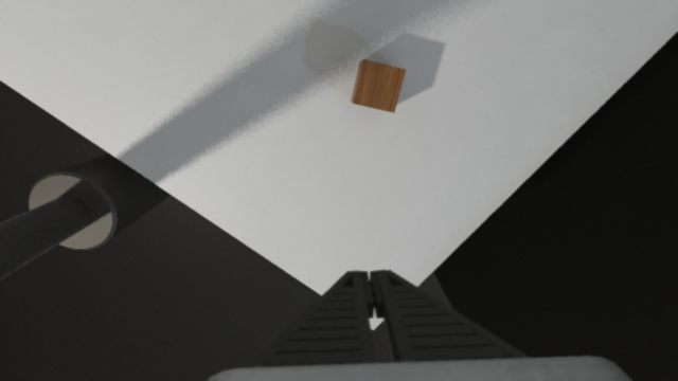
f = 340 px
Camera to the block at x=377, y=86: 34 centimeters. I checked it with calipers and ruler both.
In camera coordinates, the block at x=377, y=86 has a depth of 34 centimeters.
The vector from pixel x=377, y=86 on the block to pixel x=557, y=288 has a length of 62 centimeters.
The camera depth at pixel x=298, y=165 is 41 centimeters.
